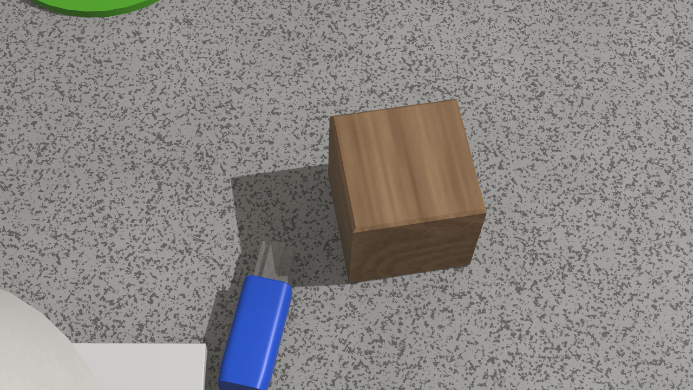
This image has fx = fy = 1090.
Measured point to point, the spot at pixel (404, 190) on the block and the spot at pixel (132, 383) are 0.11 metres apart.
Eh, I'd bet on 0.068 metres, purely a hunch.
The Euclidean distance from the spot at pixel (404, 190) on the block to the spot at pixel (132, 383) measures 0.11 metres.
